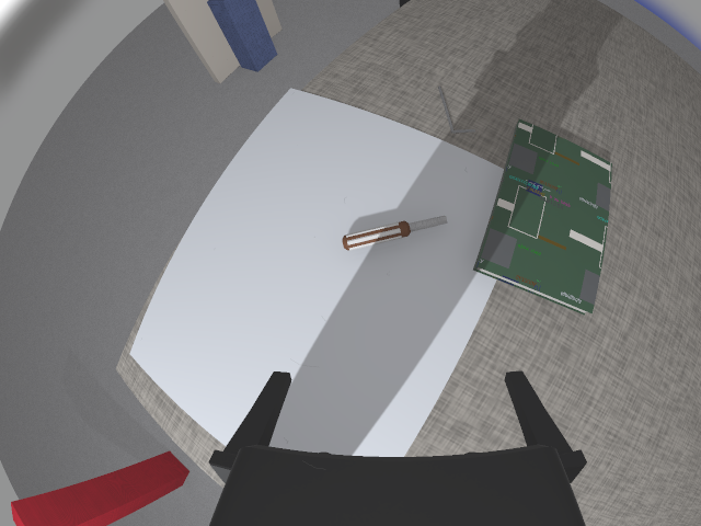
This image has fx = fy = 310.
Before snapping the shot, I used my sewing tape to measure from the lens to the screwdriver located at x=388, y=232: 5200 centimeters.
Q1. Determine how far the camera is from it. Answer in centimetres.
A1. That 5200 centimeters doesn't fit this picture. I'd estimate 29.2 centimeters.

